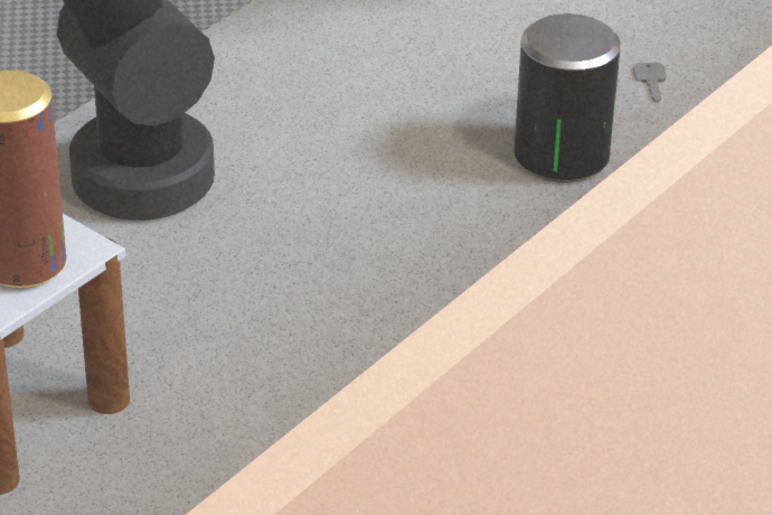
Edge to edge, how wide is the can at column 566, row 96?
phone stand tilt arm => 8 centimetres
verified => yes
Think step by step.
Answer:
Distance from the camera ≈ 166.9 cm
Endpoints: (518, 93), (615, 102)
Size in pixels = √((615 − 518)² + (102 − 93)²) = 97 px
Focal length ≈ 2220 px
True size = distance from the camera × size in pixels / focal length = 166.9 × 97 / 2220 = 7.3 cm
